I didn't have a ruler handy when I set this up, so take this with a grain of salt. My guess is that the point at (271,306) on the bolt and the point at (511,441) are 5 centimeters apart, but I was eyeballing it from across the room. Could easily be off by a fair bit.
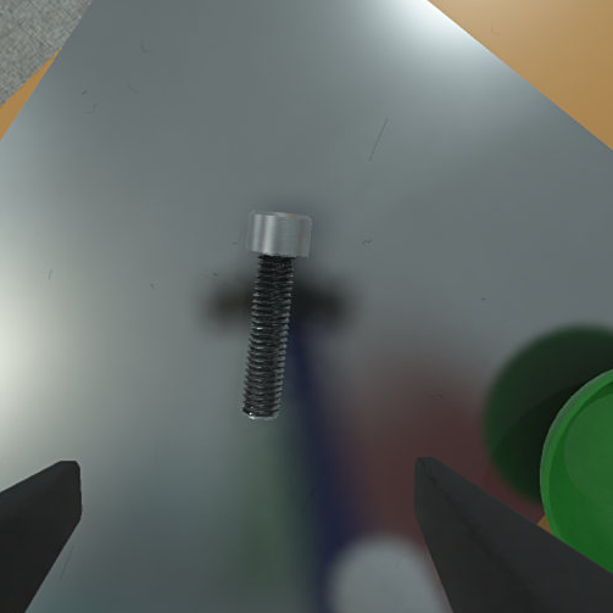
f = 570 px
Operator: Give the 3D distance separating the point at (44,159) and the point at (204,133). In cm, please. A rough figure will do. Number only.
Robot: 8
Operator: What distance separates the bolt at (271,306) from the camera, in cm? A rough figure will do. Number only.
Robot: 28
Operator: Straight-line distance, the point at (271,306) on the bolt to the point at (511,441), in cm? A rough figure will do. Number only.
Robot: 15
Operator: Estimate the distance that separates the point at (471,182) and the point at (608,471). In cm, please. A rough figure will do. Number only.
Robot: 17
